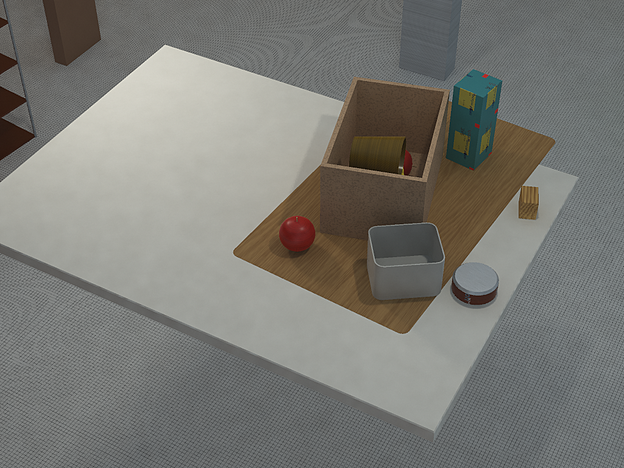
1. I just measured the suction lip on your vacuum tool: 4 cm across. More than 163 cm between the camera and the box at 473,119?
Yes.
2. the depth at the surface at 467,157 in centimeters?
216
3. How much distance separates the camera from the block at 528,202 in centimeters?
203
